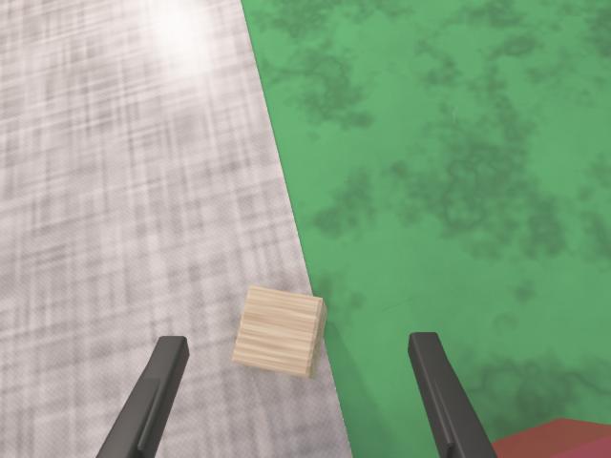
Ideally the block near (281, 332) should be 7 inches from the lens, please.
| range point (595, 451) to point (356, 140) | 6 inches |
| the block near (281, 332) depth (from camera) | 6 inches |
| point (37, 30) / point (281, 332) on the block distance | 11 inches |
